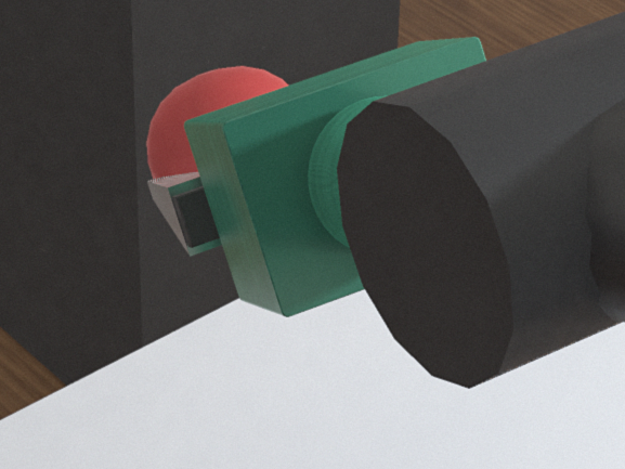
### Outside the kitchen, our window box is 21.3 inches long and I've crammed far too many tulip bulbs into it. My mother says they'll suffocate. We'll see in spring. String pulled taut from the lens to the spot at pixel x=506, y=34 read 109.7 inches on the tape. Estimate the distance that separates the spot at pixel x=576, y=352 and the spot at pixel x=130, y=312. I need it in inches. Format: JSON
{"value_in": 41.2}

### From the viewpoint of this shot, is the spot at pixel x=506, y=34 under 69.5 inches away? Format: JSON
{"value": false}

